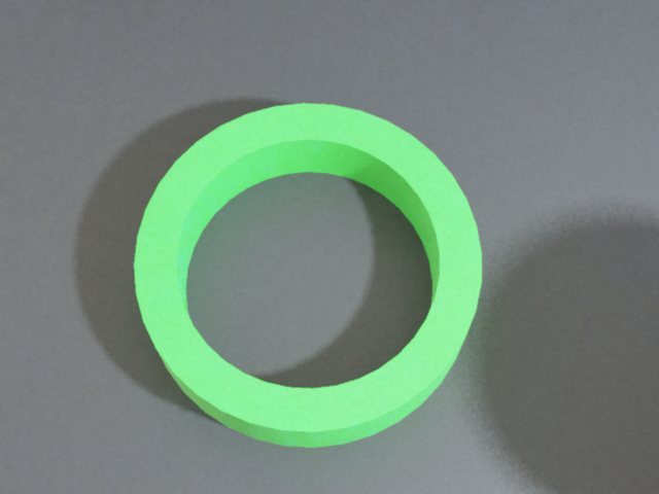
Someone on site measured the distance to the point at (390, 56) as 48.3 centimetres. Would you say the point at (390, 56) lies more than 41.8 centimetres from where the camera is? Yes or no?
Yes

